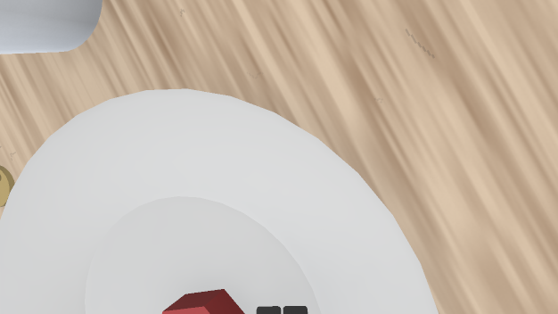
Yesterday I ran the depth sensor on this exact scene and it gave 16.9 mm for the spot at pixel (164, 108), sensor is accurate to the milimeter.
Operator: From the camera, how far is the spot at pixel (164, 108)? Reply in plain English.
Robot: About 16.9 cm, going by the photo. Is 16.9 mm a typo?
